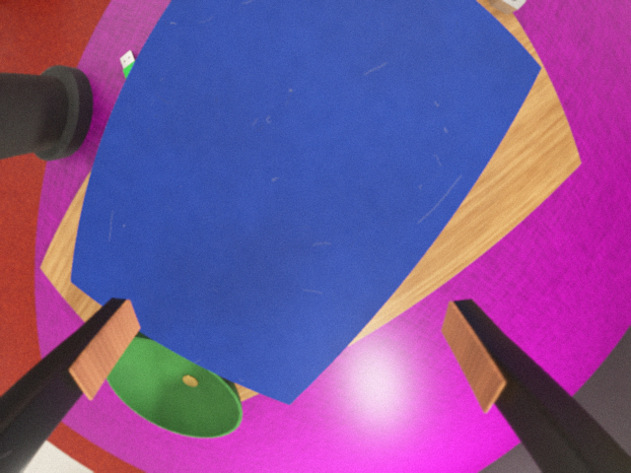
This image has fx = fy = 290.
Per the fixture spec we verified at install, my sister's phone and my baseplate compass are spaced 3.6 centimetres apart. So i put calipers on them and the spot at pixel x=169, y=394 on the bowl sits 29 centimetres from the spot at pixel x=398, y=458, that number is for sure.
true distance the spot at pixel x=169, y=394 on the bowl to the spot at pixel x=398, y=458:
29 centimetres.
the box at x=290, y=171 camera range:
9 centimetres.
